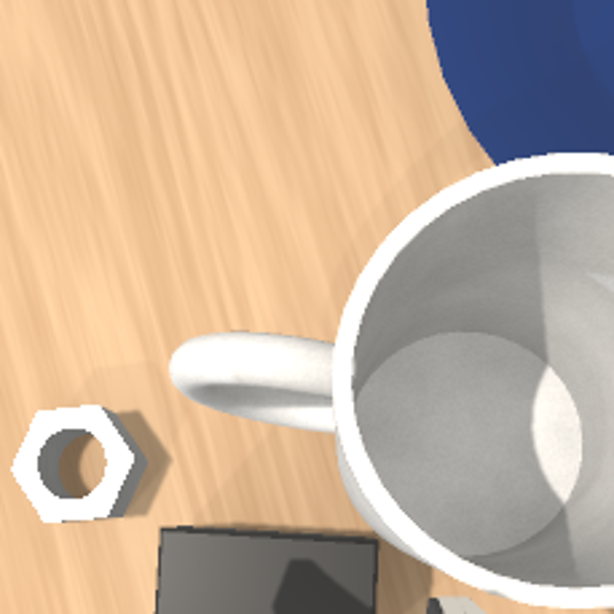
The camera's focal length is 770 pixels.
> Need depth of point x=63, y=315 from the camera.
238 millimetres
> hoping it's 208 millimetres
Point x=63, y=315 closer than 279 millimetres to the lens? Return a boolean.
true
